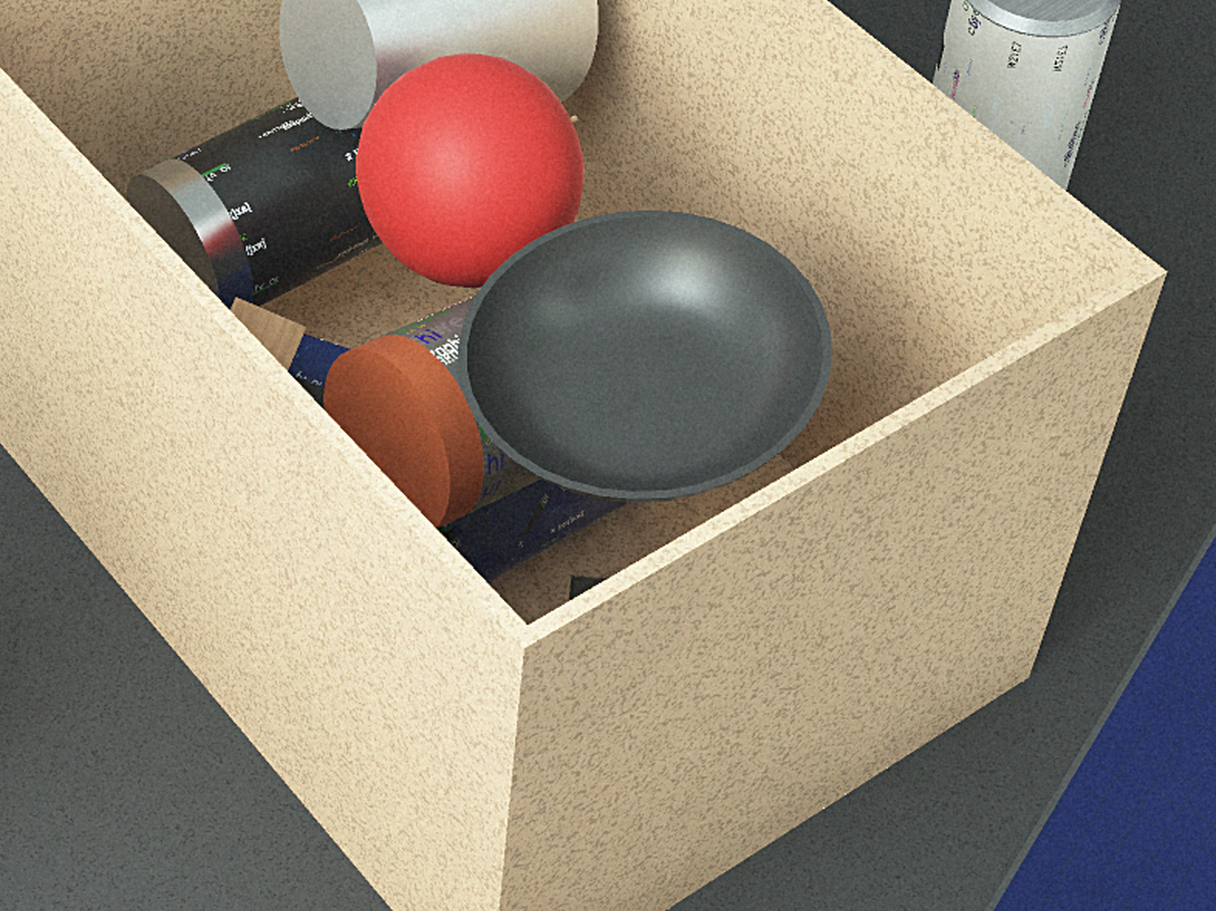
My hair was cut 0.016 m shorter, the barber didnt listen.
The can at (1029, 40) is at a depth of 1.11 m.
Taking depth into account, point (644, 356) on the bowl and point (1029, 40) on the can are 0.282 m apart.
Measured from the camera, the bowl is 0.941 m away.
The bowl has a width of 0.122 m.
